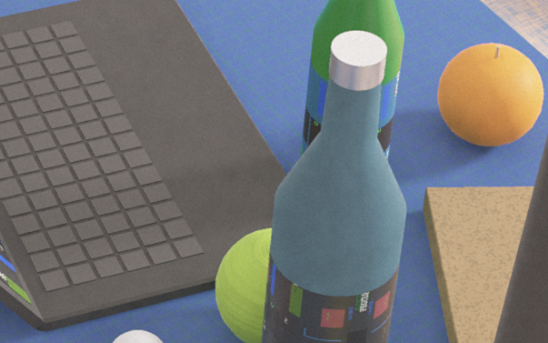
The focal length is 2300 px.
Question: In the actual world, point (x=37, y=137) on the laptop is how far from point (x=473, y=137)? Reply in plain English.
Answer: Somewhere around 31 centimetres.

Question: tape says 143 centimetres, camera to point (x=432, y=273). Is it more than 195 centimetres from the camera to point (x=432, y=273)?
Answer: No.

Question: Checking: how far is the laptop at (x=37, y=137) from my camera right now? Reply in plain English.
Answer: The camera is 148 centimetres from the laptop at (x=37, y=137).

